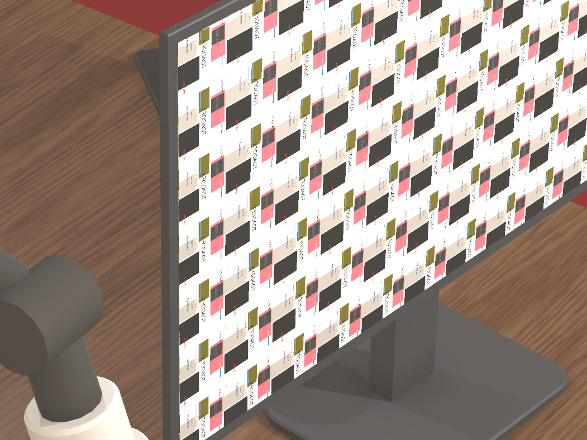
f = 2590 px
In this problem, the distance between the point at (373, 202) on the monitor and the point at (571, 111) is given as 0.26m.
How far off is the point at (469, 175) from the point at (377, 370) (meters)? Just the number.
0.18

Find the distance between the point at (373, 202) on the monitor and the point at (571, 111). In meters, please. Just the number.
0.26

